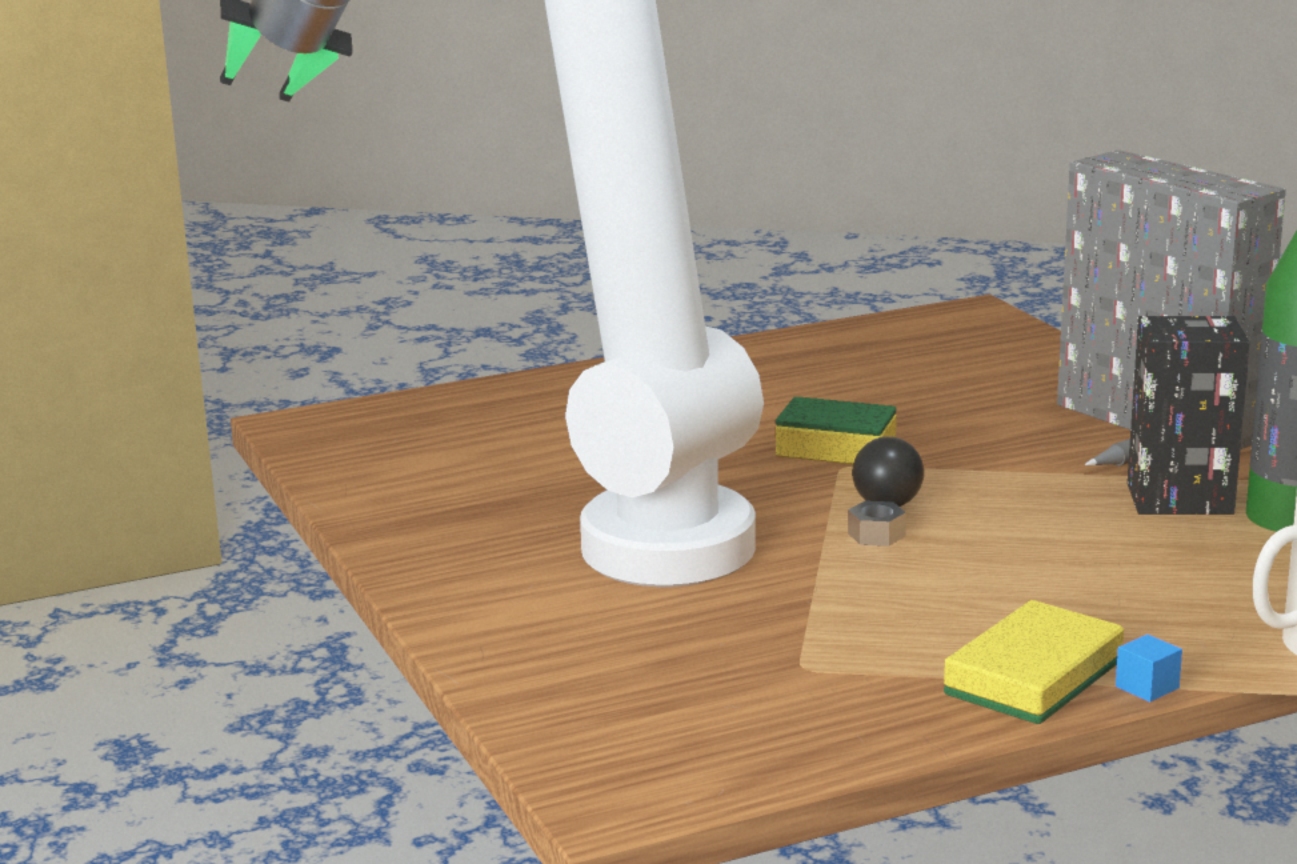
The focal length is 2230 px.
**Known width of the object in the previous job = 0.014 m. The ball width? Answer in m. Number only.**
0.05

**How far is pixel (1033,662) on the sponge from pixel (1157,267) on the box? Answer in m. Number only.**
0.51

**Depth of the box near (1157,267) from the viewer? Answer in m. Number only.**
1.84

